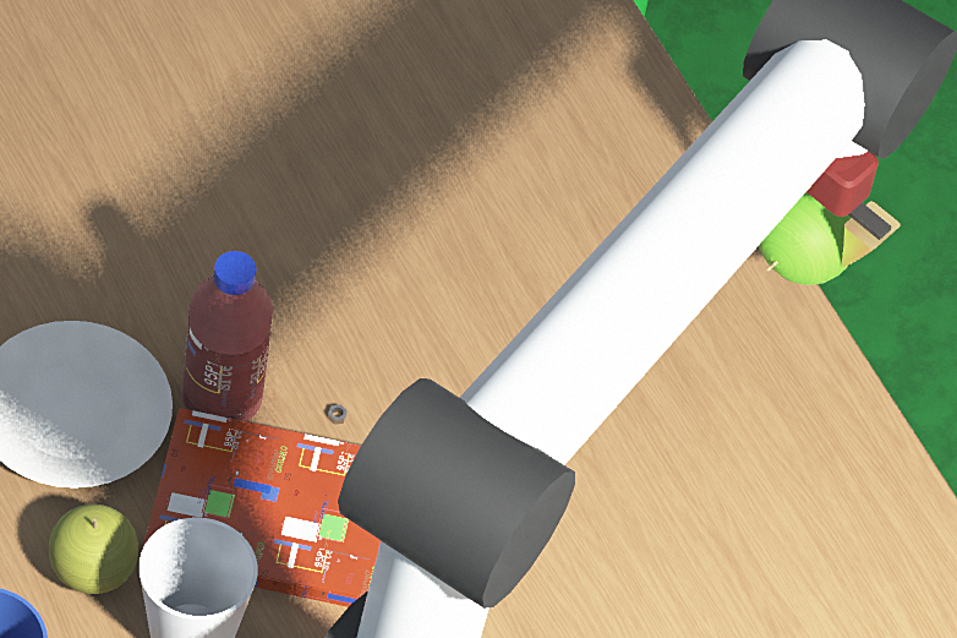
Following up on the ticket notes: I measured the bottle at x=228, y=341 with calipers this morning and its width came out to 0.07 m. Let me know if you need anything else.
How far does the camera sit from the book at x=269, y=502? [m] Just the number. 3.51
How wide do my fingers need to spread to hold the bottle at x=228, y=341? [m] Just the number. 0.07
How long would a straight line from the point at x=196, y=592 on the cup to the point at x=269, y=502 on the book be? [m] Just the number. 0.11
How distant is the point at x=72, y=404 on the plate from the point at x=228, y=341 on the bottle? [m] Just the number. 0.18
